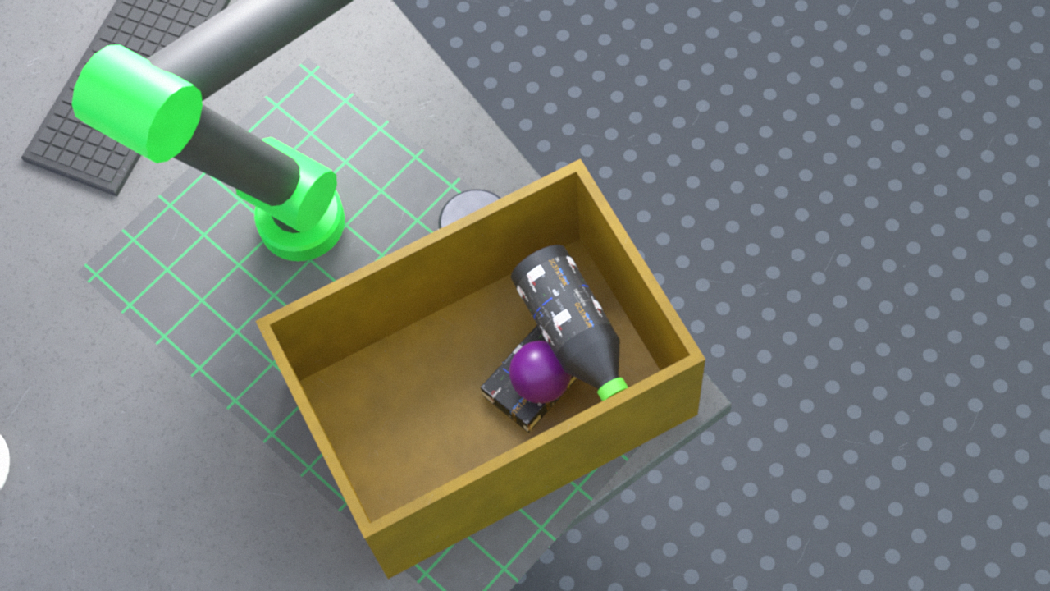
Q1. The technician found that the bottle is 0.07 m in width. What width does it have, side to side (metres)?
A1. 0.07 m

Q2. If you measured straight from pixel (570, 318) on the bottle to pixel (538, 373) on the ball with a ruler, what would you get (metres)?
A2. 0.08 m

